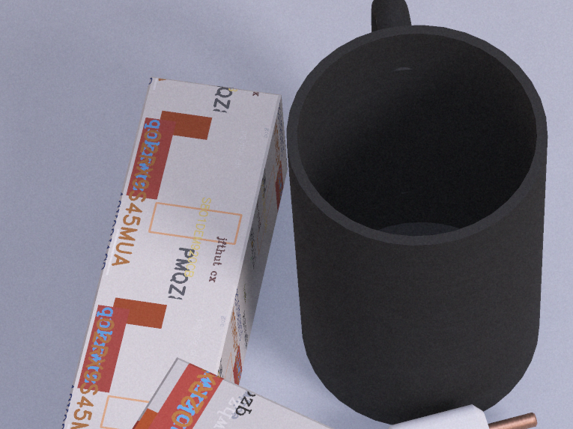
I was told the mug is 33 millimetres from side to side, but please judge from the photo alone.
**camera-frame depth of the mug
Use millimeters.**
In camera coordinates, the mug has a depth of 1018 millimetres.

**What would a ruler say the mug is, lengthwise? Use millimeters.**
The overall length of the mug works out to 122 millimetres.

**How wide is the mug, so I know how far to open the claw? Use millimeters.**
The width of the mug is 71 millimetres.

